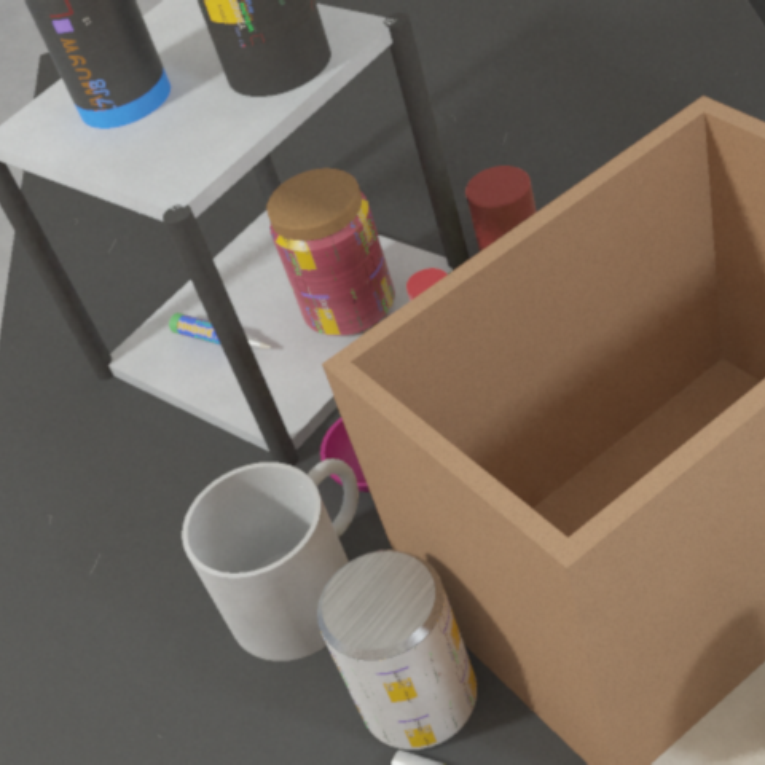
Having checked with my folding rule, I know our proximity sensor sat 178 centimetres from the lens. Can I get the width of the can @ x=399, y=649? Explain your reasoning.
Depth: about 72.9 cm
Edge pixels: (342, 677), (454, 623)
Apparent size = sqrt((454 - 342)^2 + (677 - 623)^2) = 124 px
Focal length: about 1290 px
True size = depth * apparent size / focal length = 72.9 * 124 / 1290 = 7.0 cm
